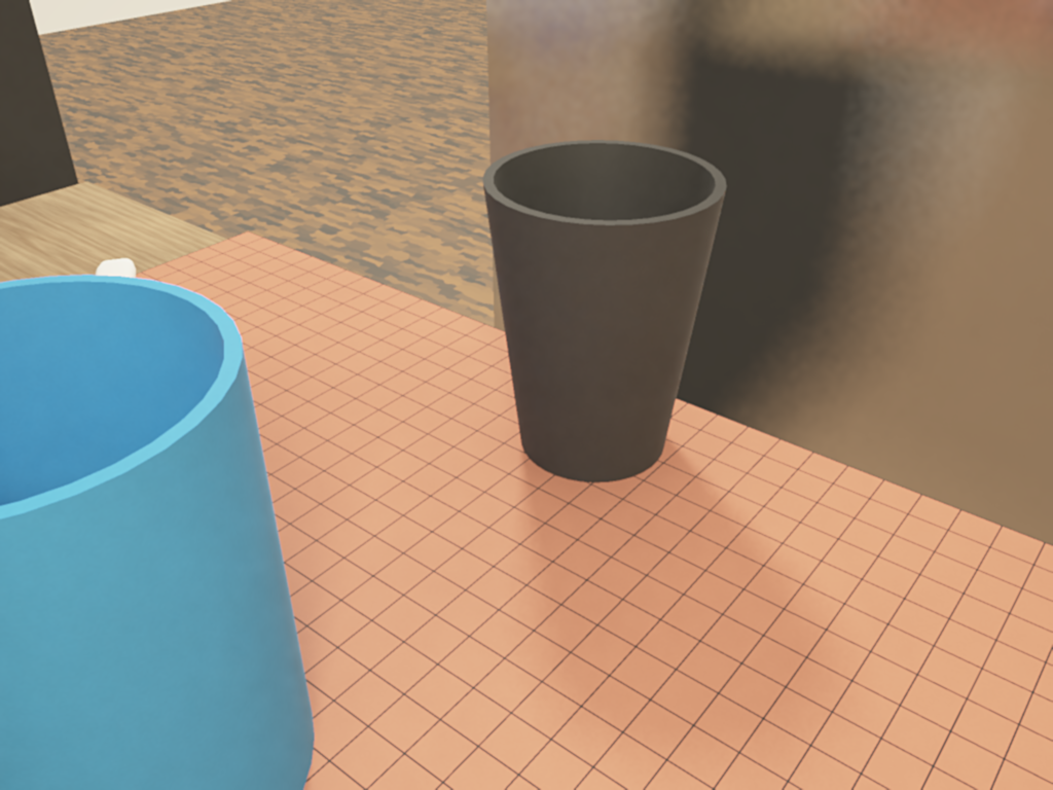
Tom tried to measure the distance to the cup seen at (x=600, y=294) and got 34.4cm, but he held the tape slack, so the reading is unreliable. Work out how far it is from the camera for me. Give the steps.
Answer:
Actual span ≈ 5.7 cm
Edges: (504, 323), (700, 295)
Span in the image = √((700 − 504)² + (323 − 295)²) = 198 px
Focal length ≈ 950 px
Distance from the camera = focal length × actual span / span in the image = 950 × 5.7 / 198 = 27.3 cm
